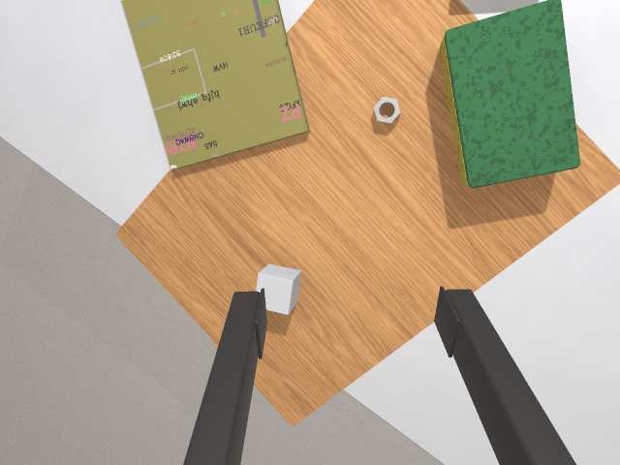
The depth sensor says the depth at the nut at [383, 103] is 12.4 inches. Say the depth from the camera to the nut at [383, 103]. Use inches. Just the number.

12.4

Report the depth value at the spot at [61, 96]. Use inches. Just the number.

15.3

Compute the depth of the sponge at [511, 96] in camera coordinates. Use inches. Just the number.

10.6

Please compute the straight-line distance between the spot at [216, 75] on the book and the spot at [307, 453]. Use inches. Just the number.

53.9

